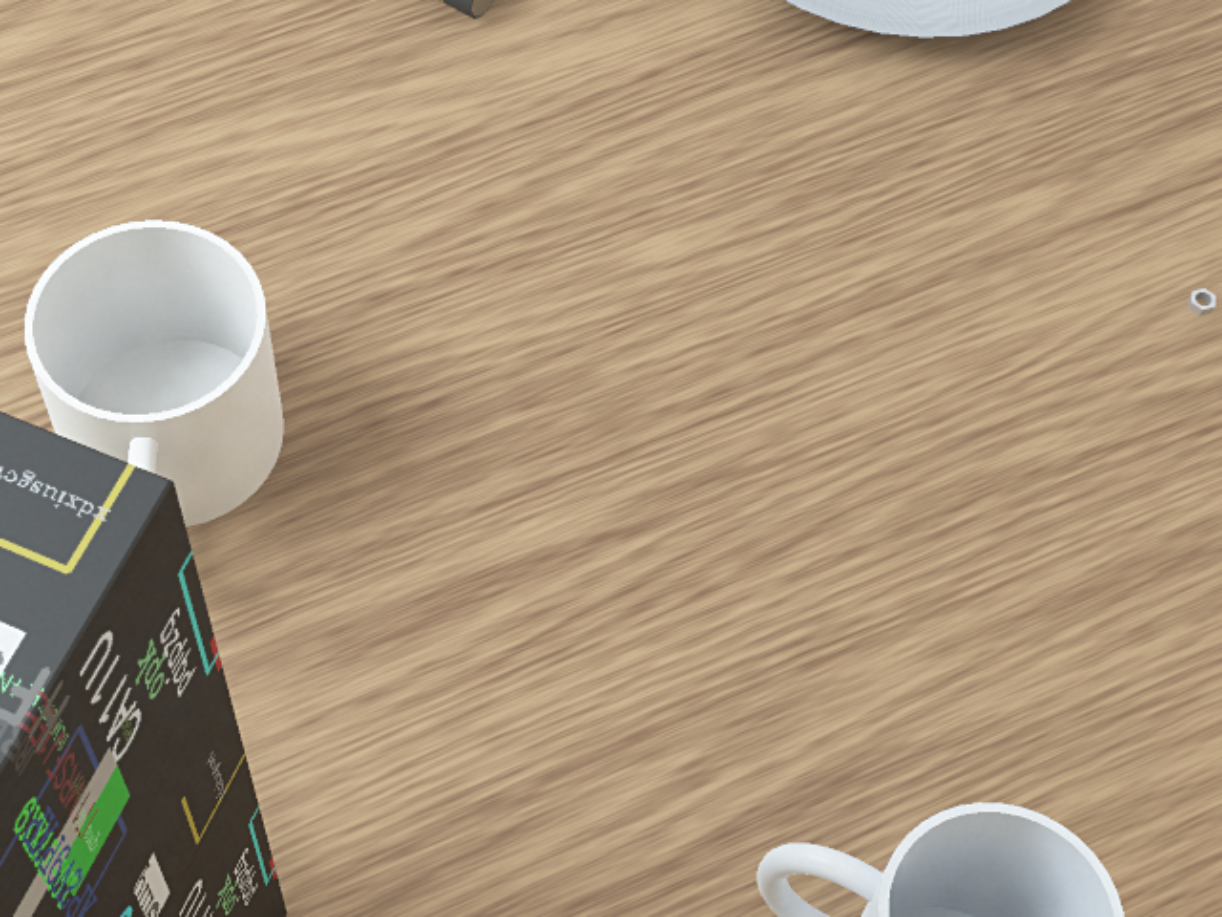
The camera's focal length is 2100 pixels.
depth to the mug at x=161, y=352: 33.7 in
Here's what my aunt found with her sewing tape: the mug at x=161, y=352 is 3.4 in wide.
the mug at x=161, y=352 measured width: 3.4 in
